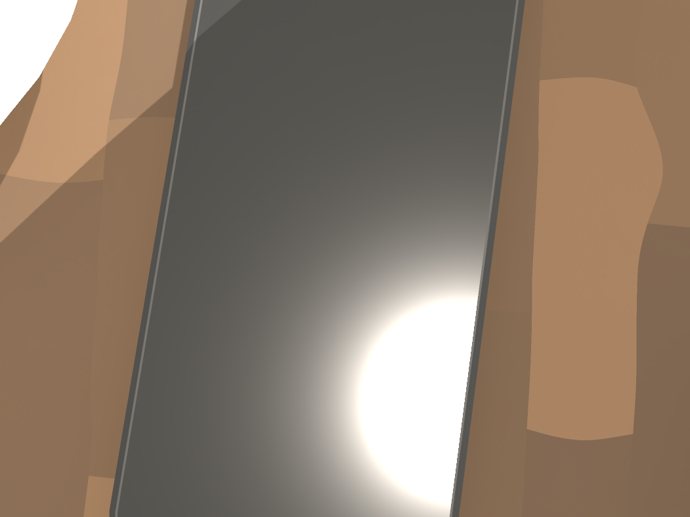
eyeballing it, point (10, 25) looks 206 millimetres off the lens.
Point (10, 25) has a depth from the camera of 368 millimetres.
